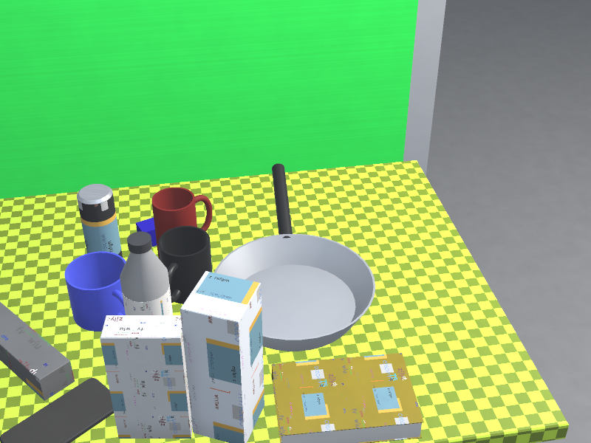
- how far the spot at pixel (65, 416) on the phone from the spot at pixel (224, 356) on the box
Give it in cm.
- Somewhere around 25.7 centimeters.
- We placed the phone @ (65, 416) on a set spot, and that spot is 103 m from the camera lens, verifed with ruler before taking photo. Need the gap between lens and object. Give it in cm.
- That 103 m doesn't fit this picture. I'd estimate 103 centimeters.
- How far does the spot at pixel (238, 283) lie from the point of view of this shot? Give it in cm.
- The camera is 93.4 centimeters from the spot at pixel (238, 283).
